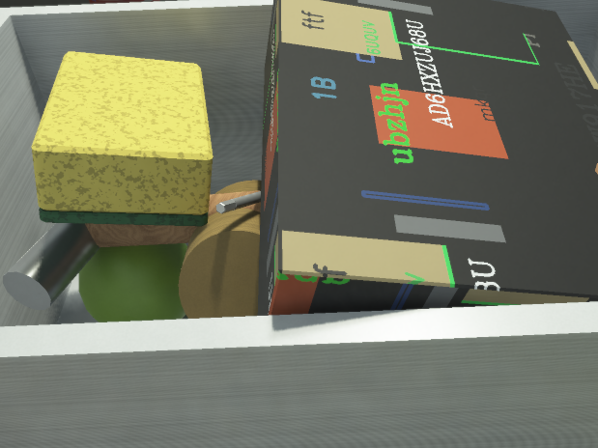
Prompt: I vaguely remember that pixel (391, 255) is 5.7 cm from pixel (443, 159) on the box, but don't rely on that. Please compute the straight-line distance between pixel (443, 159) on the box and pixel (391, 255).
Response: 5.6 cm

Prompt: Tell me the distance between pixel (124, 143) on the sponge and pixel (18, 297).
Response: 11.3 cm

